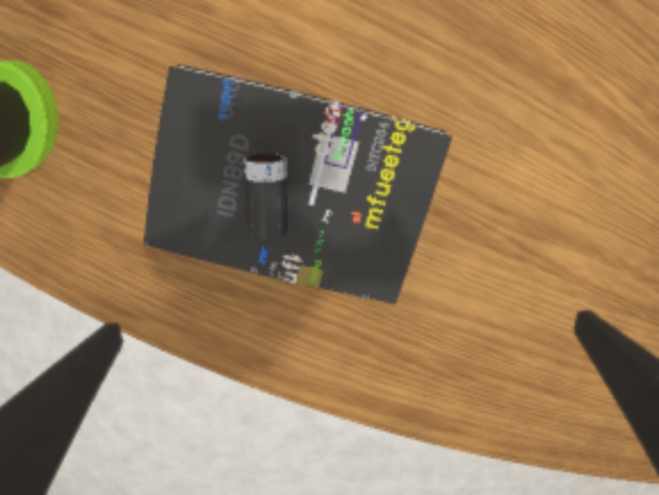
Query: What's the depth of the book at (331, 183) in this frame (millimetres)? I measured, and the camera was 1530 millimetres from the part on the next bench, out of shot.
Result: Roughly 321 millimetres
